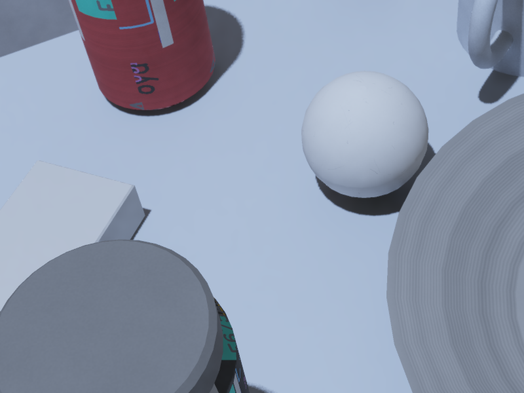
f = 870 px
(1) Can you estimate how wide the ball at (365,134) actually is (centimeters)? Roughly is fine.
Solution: 5cm
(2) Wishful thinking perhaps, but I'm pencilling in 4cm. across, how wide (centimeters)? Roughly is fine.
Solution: 5cm
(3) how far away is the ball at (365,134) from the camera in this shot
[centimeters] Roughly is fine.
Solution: 37cm
